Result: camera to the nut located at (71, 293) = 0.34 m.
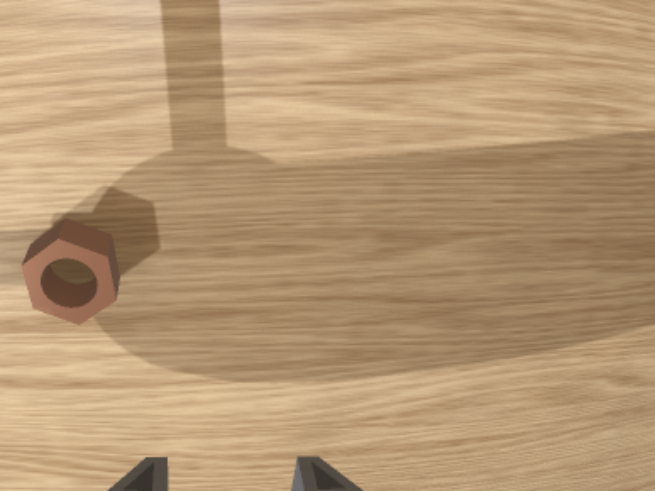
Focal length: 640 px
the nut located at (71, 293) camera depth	0.34 m
